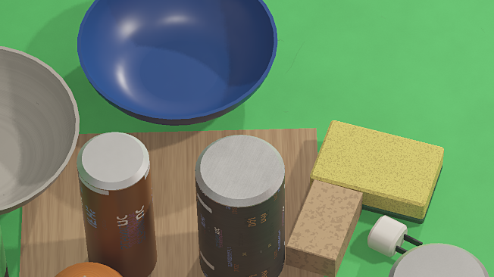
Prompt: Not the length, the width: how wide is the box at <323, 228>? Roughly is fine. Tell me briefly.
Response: Looks like 4 centimetres.

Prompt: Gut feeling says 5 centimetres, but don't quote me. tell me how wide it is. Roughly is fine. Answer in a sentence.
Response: It's about 4 centimetres across.

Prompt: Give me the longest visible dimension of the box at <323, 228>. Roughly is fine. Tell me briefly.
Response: About 7 centimetres, I think.

